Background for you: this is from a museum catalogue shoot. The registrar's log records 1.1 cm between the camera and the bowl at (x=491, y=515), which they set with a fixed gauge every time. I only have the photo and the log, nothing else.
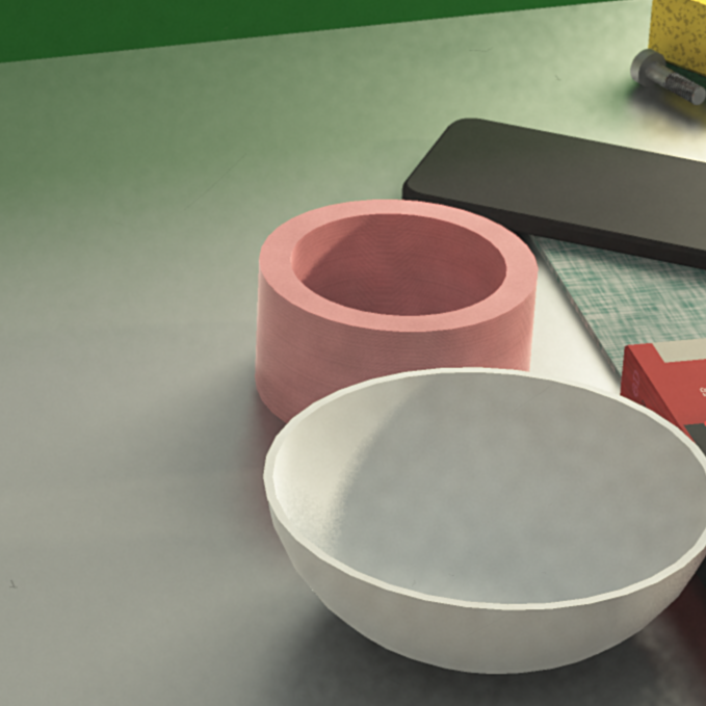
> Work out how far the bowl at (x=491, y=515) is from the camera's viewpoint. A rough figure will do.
That 1.1 cm doesn't fit this picture. I'd estimate 1.15 m.
